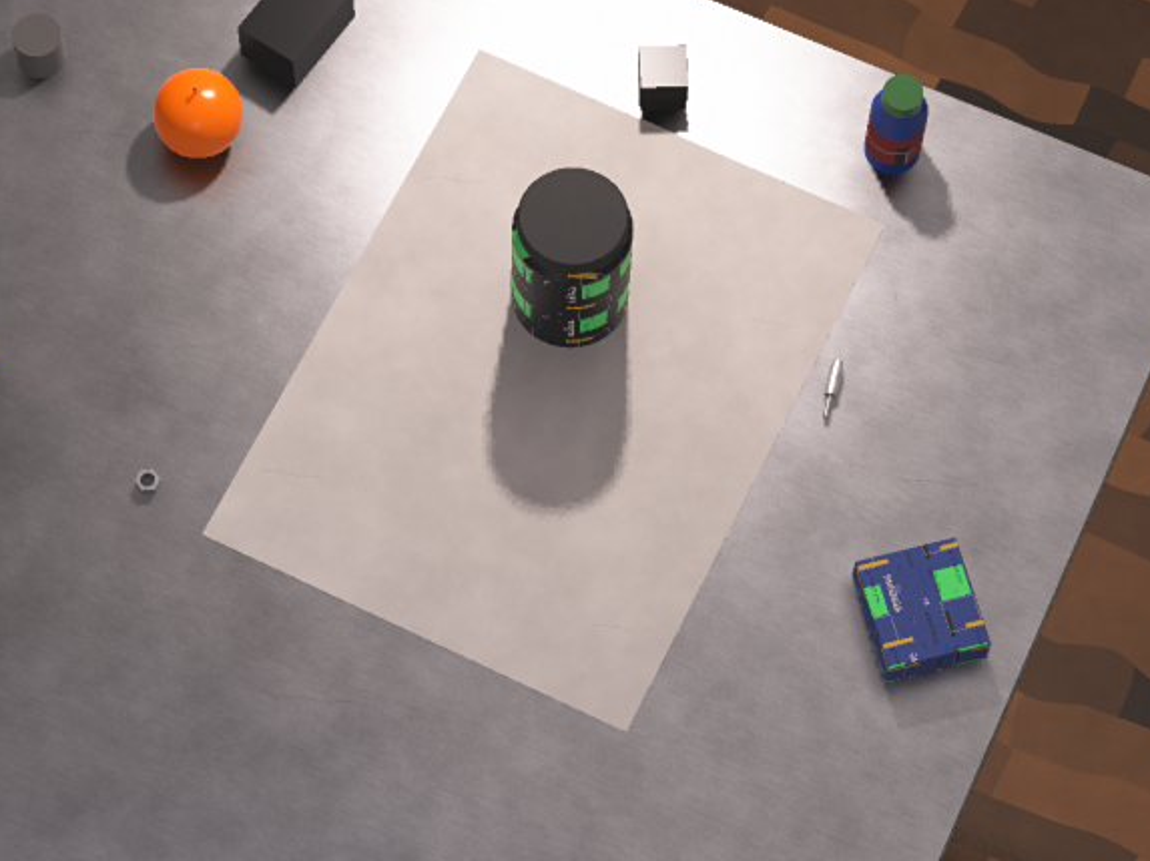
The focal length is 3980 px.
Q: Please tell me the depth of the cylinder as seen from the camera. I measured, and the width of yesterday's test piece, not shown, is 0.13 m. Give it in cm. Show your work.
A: True span ≈ 3.8 cm
Edges: (14, 50), (64, 40)
Apparent span = √((64 - 14)² + (50 - 40)²) = 51 px
Depth = focal length · true span / apparent span = 3980 · 3.8 / 51 = 296.5 cm
